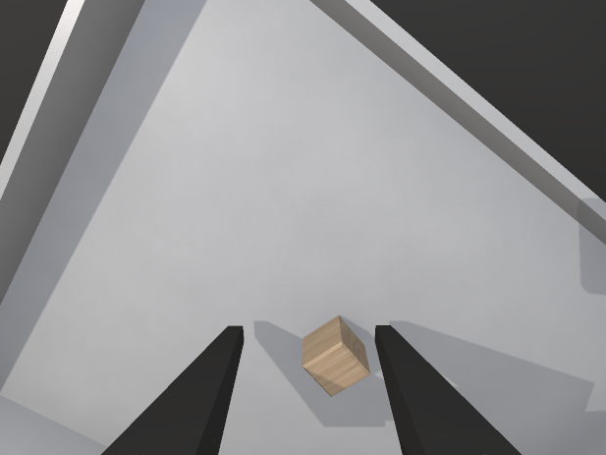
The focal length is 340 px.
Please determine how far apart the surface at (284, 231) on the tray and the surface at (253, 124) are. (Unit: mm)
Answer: 48
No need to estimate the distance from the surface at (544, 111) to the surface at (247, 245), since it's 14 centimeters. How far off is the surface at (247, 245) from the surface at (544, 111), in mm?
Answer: 140
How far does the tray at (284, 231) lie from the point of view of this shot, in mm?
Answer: 156
